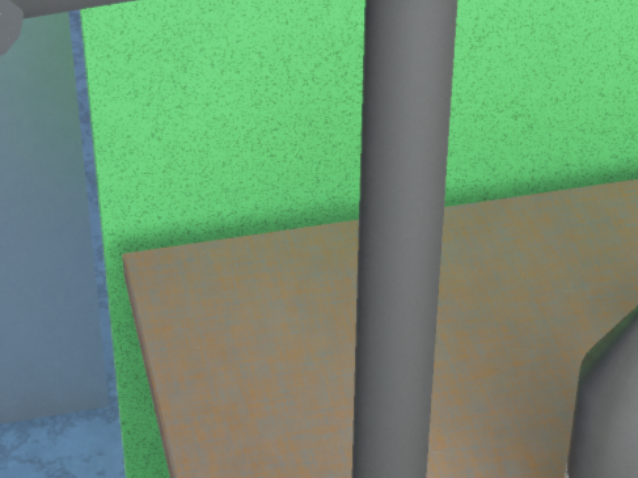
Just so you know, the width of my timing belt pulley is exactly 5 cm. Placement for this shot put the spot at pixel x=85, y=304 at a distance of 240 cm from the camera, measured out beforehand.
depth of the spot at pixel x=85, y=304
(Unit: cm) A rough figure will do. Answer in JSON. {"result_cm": 240}
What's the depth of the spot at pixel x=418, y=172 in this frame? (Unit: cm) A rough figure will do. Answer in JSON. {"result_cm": 77}
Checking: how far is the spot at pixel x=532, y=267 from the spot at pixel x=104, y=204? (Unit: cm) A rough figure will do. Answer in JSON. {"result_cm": 35}
